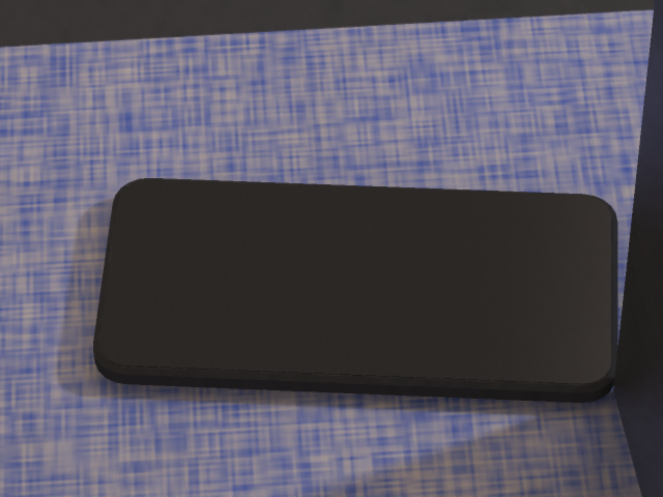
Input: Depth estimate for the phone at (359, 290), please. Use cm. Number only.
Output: 85.1
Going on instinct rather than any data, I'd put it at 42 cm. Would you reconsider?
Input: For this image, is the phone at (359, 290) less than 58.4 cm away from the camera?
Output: No.
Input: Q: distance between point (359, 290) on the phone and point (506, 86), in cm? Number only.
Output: 9.9
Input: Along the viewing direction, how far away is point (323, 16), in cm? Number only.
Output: 178.6
